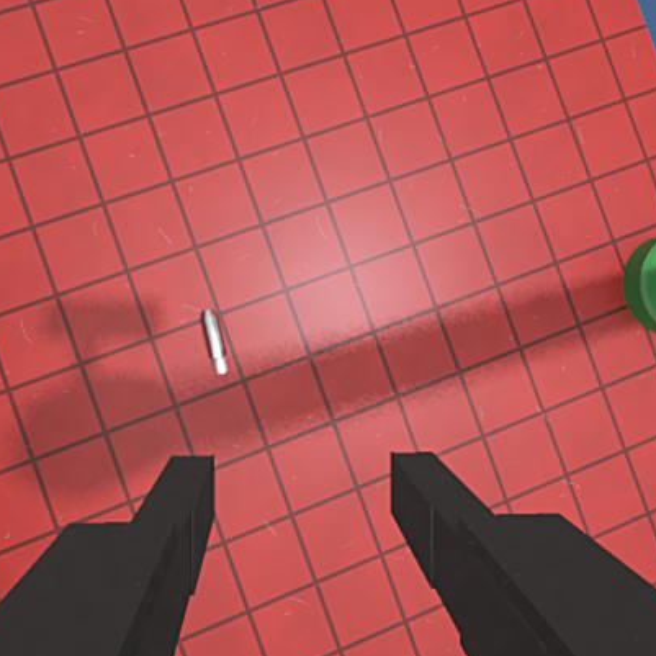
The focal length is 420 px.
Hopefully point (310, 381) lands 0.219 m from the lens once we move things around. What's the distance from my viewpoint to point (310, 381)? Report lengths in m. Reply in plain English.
Approximately 0.349 m.
